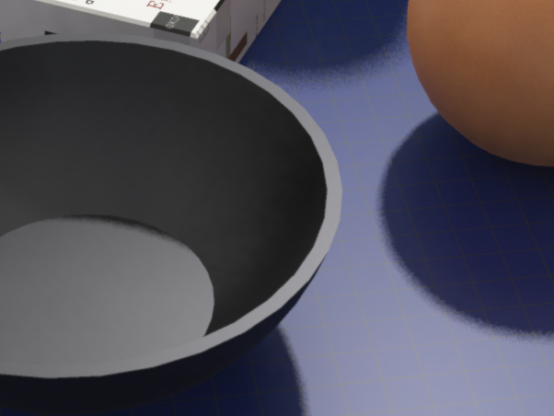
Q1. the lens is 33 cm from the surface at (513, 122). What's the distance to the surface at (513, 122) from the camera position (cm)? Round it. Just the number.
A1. 33

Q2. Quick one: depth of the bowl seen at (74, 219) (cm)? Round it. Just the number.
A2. 34

